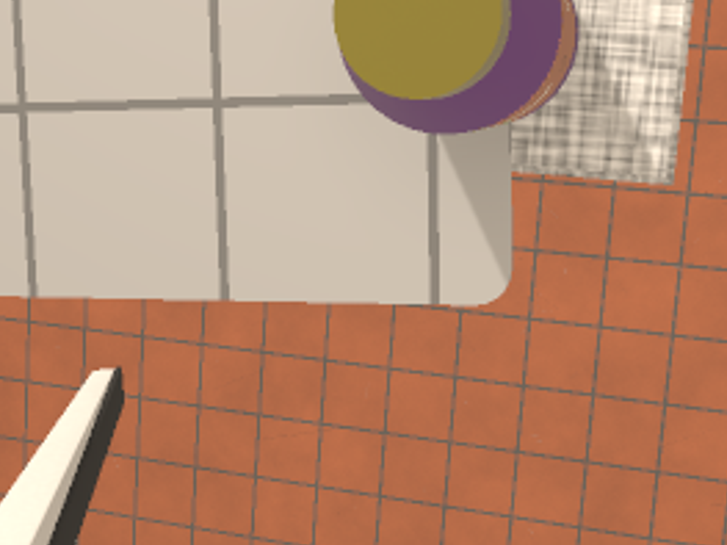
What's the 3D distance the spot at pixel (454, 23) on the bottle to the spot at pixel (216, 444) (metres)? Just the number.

0.945

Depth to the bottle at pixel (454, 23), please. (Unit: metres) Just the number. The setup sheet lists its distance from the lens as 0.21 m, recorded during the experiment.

0.21

